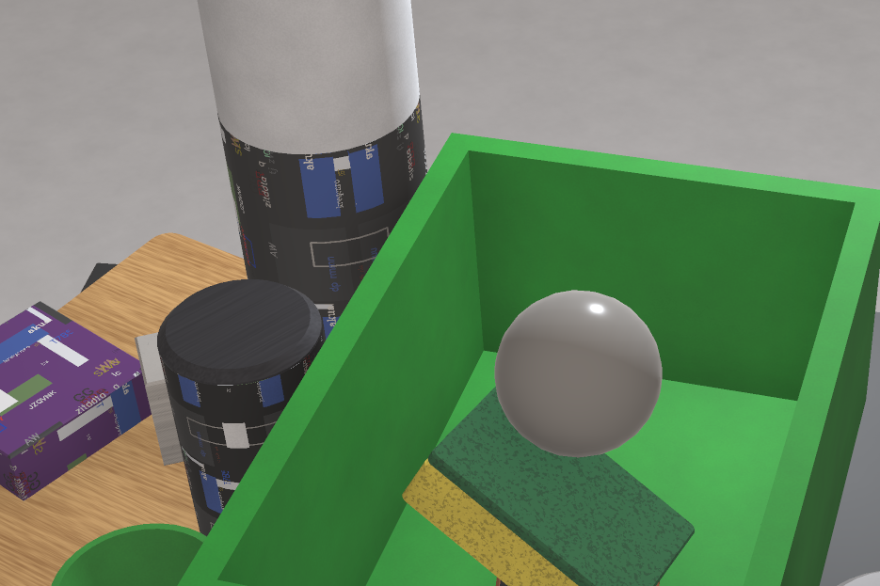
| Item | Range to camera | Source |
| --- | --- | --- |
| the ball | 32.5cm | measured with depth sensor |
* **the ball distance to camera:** 32.5cm
